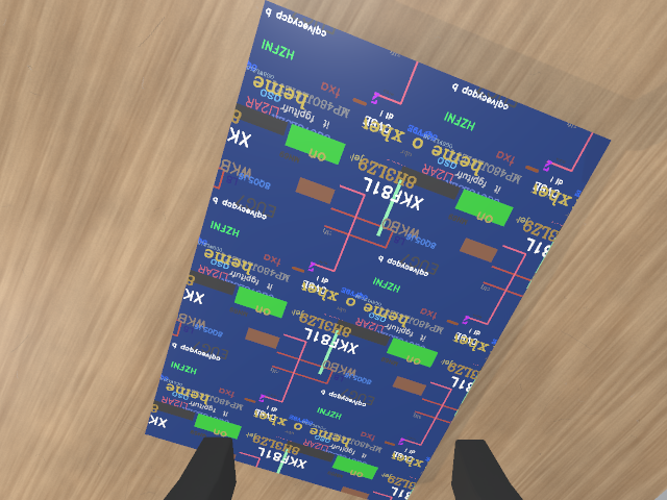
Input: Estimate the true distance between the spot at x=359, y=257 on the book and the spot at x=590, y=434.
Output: 7.3 in
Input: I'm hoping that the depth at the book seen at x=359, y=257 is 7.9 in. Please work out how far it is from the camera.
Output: 8.4 in
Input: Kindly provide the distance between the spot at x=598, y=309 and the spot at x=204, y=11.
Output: 9.6 in
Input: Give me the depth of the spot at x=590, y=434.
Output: 10.4 in
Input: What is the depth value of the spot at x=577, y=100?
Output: 8 in
